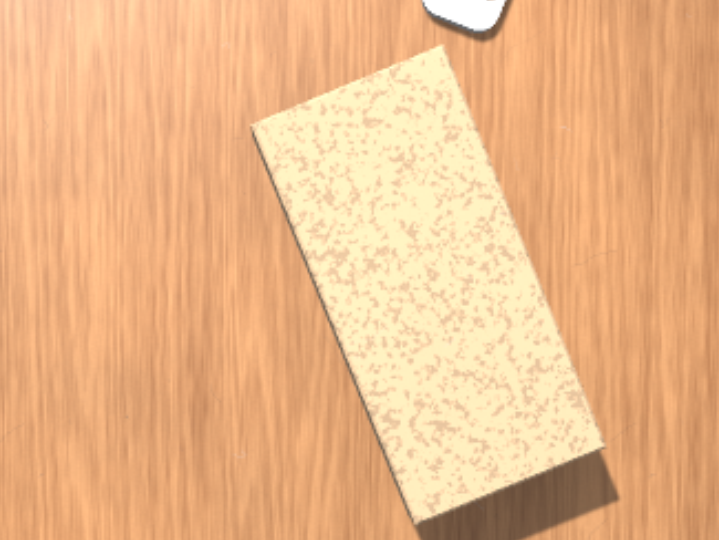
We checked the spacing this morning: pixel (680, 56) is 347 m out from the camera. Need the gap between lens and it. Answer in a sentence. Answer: Roughly 347 millimetres. The 347 m figure must have the wrong number or unit.
